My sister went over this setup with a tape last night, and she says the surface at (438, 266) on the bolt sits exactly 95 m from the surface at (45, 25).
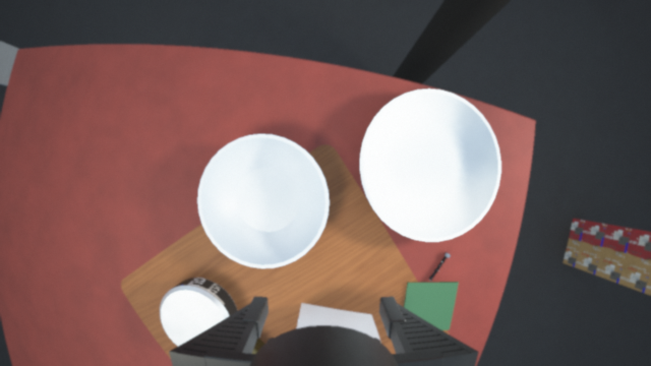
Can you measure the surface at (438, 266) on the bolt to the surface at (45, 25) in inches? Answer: Roughly 95 in. The 95 m figure must have the wrong number or unit.
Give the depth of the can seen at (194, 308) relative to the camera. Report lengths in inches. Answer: about 11 in
